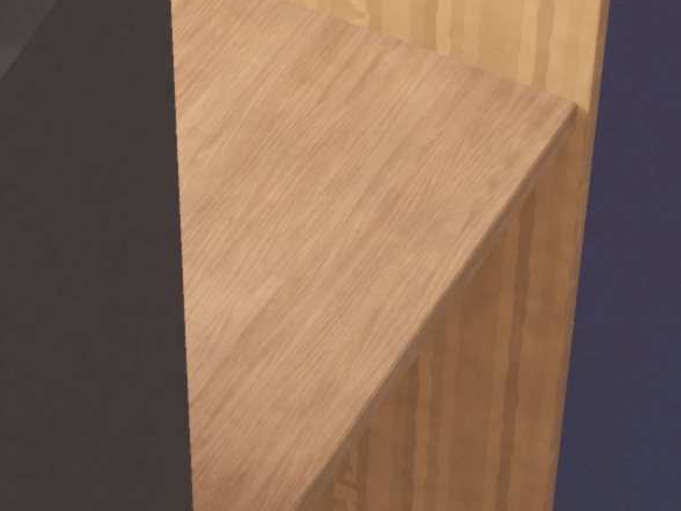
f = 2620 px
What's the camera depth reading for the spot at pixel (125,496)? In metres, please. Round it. About 1.7 m.
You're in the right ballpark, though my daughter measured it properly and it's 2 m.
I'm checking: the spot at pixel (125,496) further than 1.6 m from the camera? Yes.
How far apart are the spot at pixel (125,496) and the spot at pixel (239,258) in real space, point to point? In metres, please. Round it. About 0.4 m.
